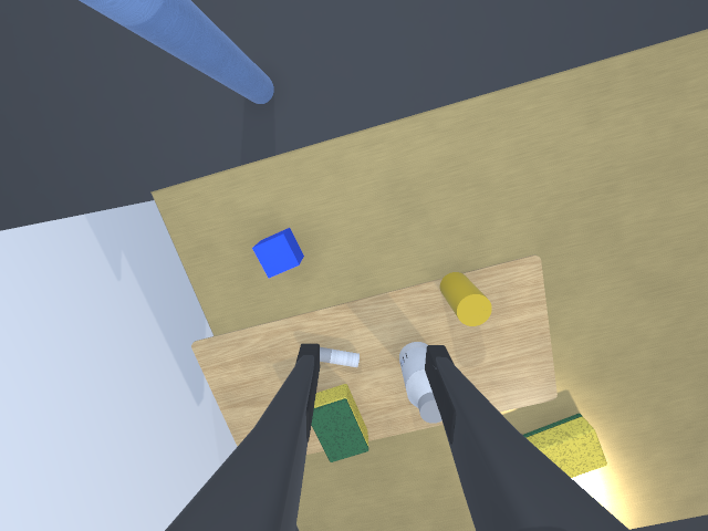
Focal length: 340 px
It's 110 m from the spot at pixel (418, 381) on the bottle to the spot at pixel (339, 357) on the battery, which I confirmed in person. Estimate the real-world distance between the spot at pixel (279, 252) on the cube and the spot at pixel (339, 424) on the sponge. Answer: About 244 millimeters, straight-line.
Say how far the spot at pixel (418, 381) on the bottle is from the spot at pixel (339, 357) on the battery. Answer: I think there's been a mix-up: it looks like 112 millimeters, not 110 m.
